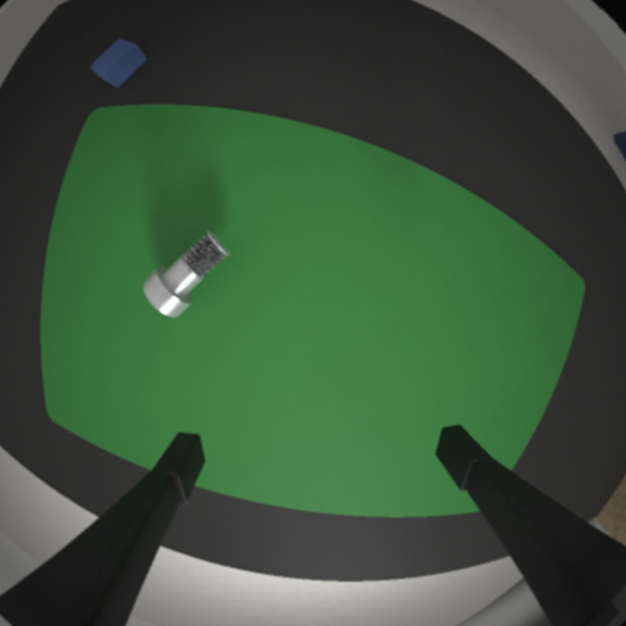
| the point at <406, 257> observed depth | 14.1 cm |
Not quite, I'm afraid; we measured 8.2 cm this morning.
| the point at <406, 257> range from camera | 8.2 cm |
